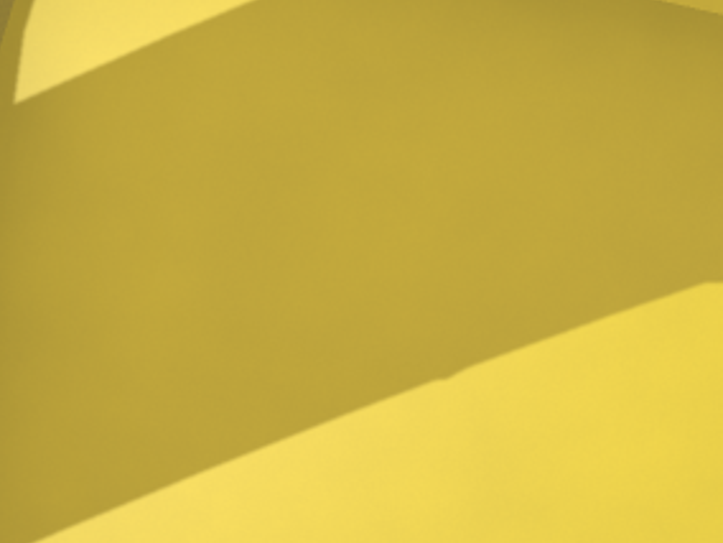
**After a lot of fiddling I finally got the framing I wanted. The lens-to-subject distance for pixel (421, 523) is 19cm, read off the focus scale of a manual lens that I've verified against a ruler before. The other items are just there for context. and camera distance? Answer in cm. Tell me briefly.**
19 centimeters from the camera.

